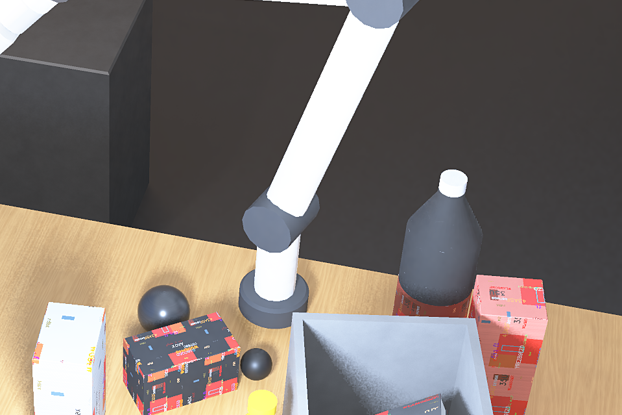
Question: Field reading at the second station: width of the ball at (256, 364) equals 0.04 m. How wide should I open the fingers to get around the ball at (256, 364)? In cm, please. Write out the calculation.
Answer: True size: about 4.0 cm (as stated)
Answer: 4.0 cm
